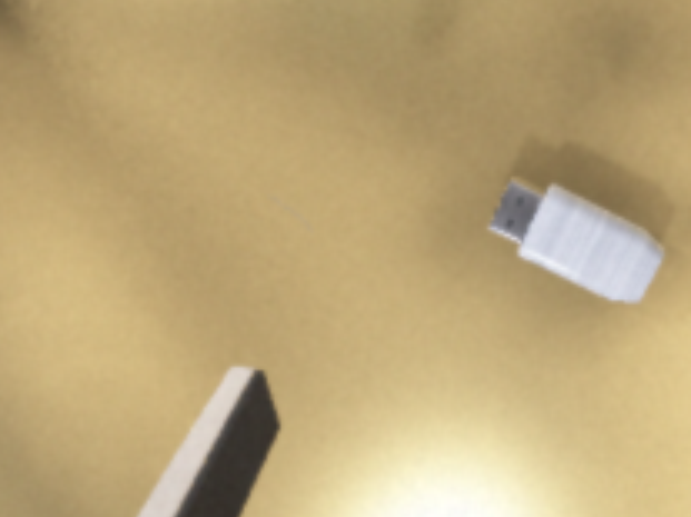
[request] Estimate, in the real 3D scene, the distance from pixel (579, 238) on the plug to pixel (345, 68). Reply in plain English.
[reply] Pixel (579, 238) on the plug and pixel (345, 68) are 73 millimetres apart.
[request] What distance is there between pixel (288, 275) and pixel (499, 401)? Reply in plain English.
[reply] The vector from pixel (288, 275) to pixel (499, 401) has a length of 67 millimetres.
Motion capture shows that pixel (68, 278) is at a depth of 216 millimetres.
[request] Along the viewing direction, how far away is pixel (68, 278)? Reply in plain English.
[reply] The camera sees pixel (68, 278) at a depth of 216 millimetres.
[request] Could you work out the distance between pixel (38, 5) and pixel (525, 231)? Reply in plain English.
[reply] Between pixel (38, 5) and pixel (525, 231), the distance is 150 millimetres.
